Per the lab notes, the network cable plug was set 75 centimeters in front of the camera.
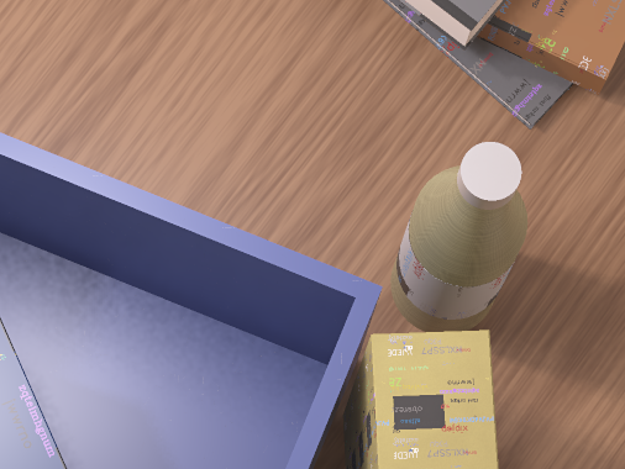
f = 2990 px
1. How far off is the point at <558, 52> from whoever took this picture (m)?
1.68 m
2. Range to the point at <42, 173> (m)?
1.52 m
